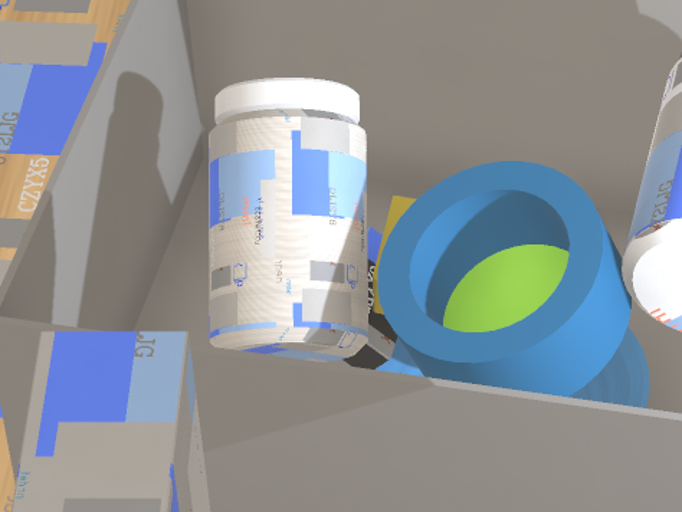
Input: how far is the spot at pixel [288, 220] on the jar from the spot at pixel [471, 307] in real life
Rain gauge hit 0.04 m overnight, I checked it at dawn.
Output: 0.12 m
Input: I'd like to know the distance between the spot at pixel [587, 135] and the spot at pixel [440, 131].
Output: 0.08 m
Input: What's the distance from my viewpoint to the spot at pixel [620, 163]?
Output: 1.58 m
